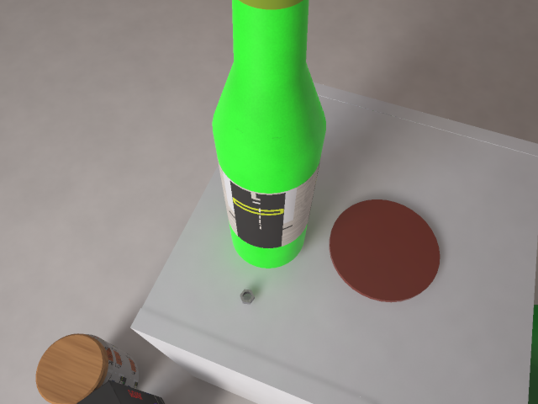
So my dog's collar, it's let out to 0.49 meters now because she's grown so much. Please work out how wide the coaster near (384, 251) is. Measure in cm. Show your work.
Distance from the camera ≈ 32.3 cm
Opposite edges: (334, 225), (435, 276)
Size in pixels = √((435 - 334)² + (276 - 225)²) = 113 px
Focal length ≈ 410 px
True size = distance from the camera × size in pixels / focal length = 32.3 × 113 / 410 = 8.9 cm
